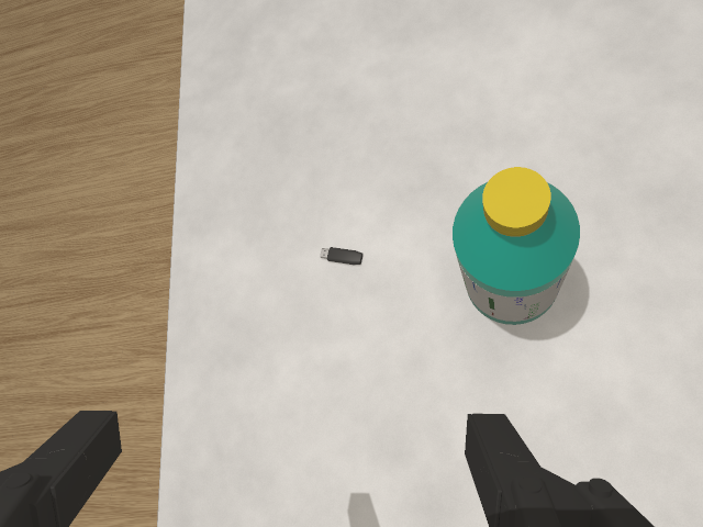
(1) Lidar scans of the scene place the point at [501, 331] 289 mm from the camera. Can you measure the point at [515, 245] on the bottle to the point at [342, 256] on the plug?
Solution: 144 mm
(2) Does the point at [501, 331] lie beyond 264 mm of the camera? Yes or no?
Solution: yes
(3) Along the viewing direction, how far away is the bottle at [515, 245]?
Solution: 195 mm
